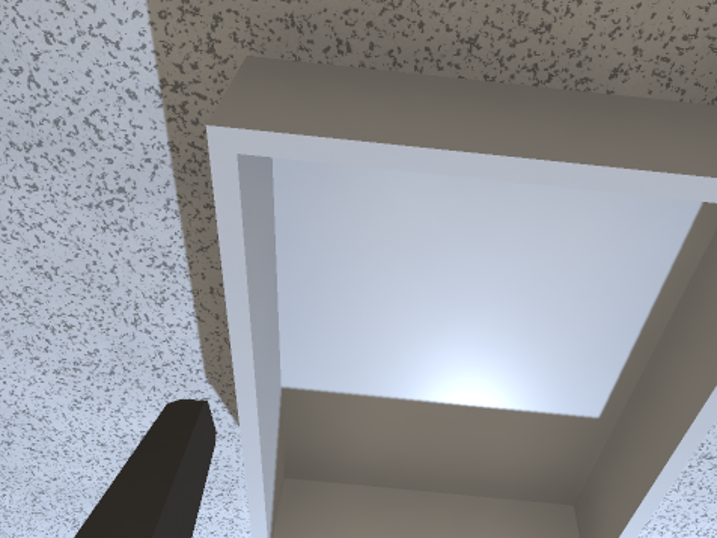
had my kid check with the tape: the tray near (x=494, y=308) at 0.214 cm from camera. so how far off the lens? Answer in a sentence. That 0.214 cm doesn't fit this picture. I'd estimate 0.214m.
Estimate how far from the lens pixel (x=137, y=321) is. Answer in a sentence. I'd say 0.239m.
